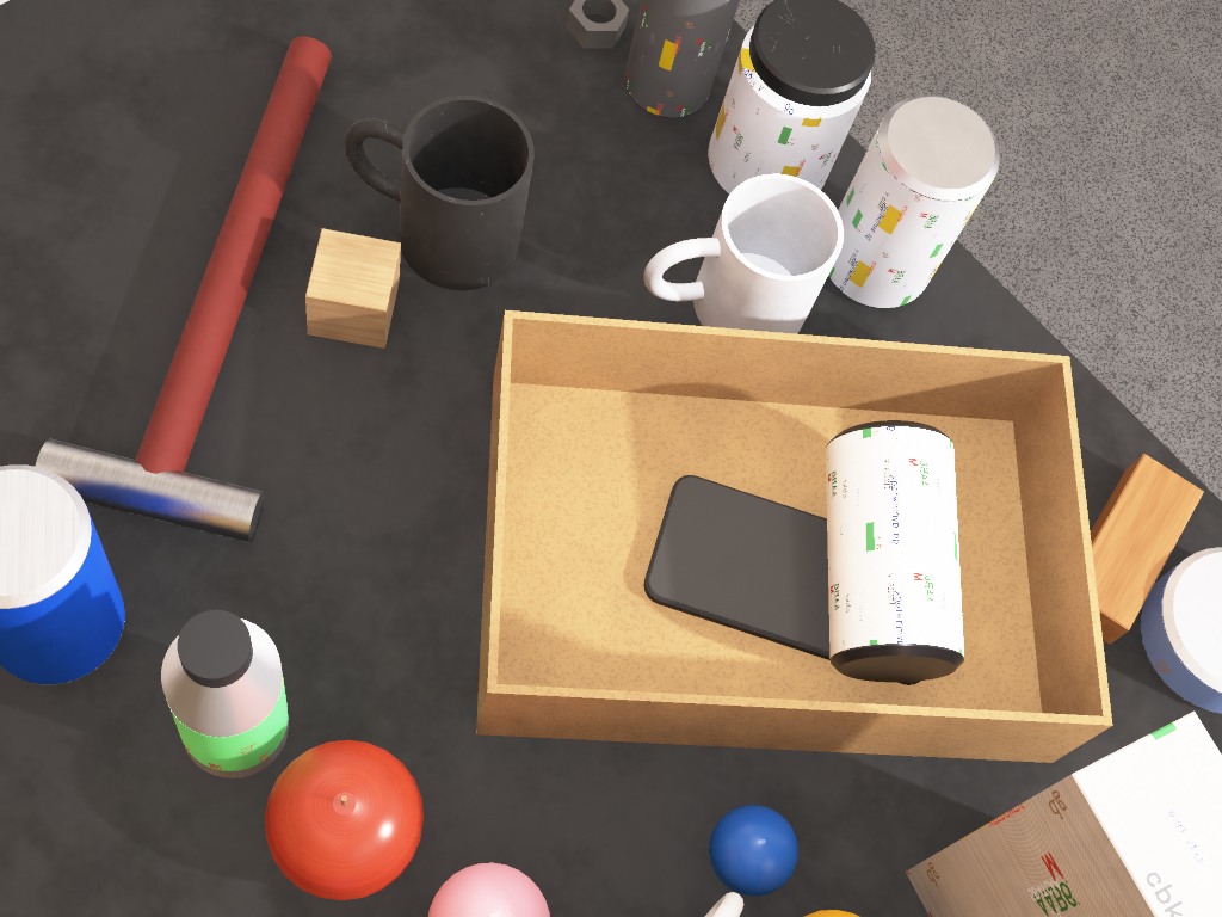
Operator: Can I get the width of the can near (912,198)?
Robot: 6.3cm
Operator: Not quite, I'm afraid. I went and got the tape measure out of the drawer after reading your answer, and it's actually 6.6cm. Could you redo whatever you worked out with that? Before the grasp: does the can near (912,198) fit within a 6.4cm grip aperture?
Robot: Nope
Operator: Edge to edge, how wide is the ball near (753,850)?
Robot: 4.3cm
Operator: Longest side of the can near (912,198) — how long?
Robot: 13.6cm
